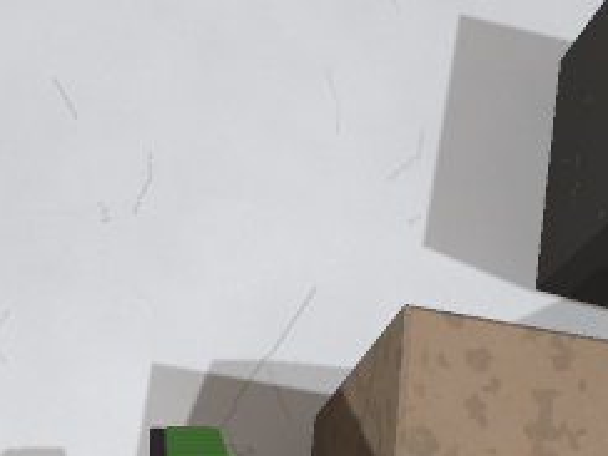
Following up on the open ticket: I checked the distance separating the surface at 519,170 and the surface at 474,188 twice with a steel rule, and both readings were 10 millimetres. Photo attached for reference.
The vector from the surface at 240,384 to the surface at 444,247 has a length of 47 millimetres.
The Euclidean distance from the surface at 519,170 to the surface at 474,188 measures 10 millimetres.
